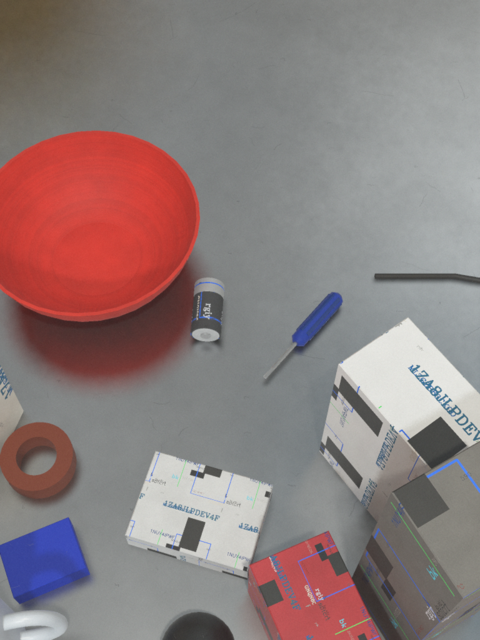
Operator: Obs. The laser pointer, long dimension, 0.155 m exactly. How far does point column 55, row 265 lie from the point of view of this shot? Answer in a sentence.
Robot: It's 0.824 m away.
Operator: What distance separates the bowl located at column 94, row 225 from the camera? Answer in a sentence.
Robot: I'd estimate 0.846 m.
